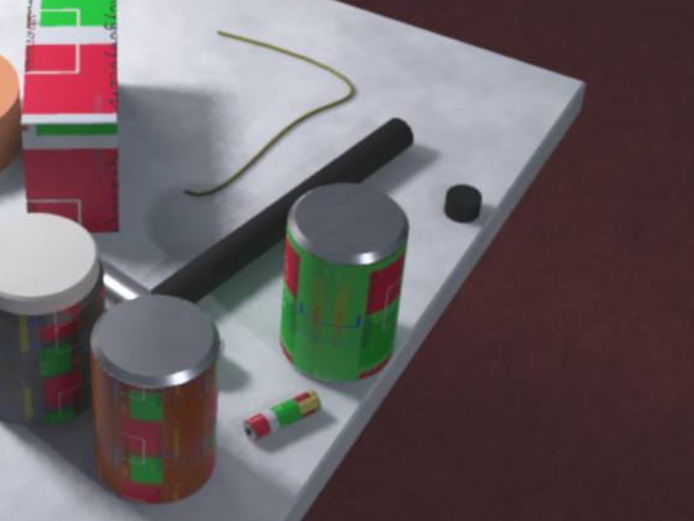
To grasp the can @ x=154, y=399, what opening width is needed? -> About 7.1 cm.
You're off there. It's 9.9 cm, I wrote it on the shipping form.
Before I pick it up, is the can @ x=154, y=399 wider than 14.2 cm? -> No
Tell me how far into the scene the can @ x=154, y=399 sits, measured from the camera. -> It's 145.4 cm away.
